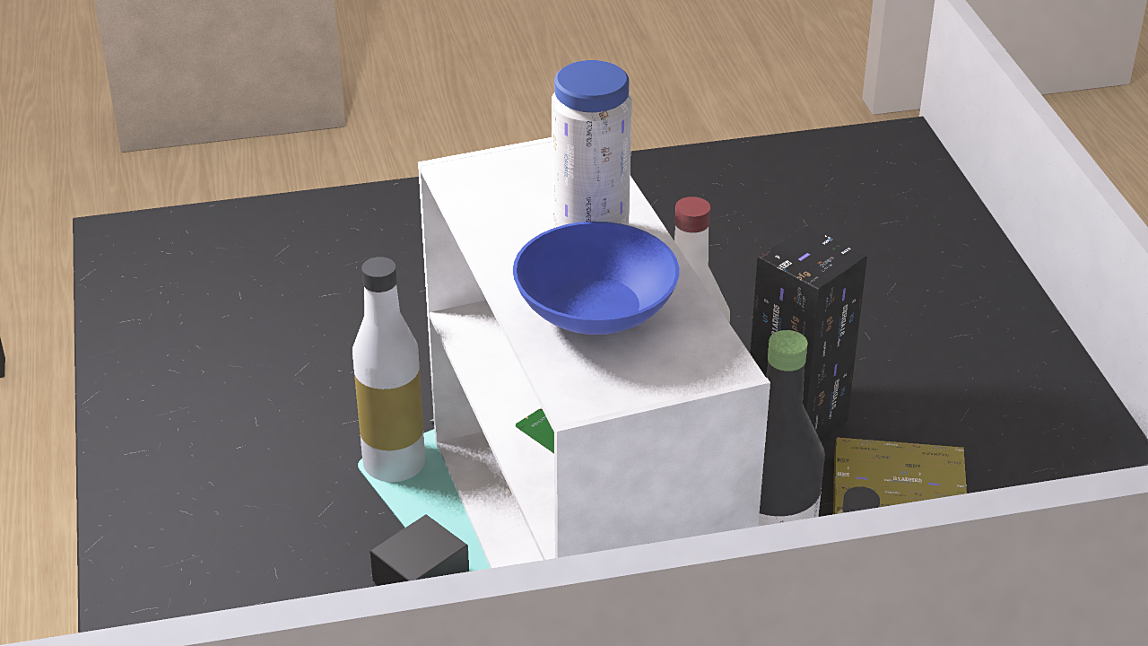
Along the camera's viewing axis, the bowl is 1.47 m out.
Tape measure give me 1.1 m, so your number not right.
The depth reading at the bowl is 1.1 m.
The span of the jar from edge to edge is 0.05 m.
